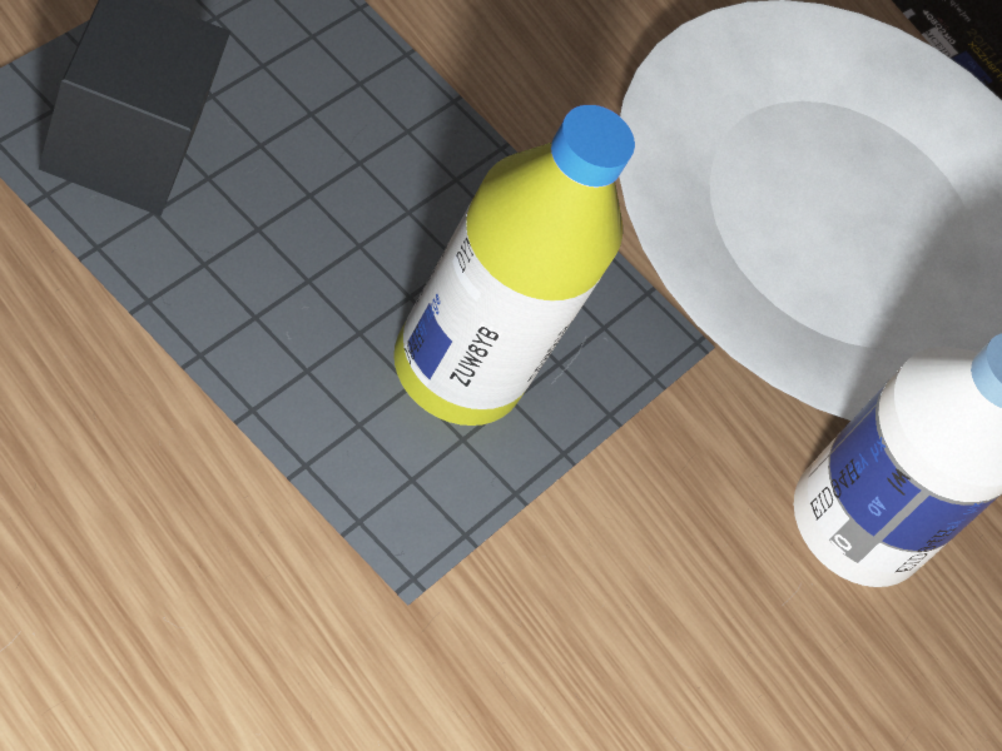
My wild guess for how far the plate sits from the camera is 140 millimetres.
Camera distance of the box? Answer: It's 925 millimetres away.
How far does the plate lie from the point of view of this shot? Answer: I'd say 1114 millimetres.
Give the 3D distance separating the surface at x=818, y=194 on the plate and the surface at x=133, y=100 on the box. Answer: I'd say 369 millimetres.
